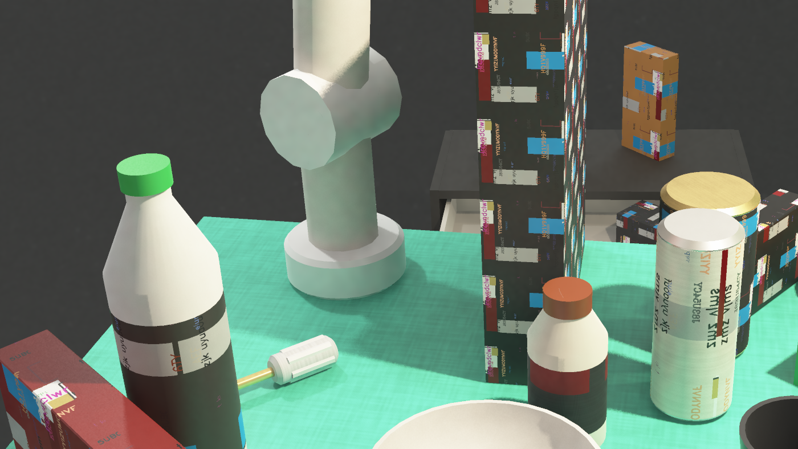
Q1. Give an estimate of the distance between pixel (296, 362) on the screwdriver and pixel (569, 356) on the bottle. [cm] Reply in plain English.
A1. I'd say 21.1 cm.

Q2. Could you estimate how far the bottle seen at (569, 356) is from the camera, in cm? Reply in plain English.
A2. Approximately 72.1 cm.

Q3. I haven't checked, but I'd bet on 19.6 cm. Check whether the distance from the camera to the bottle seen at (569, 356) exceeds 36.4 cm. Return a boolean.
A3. True

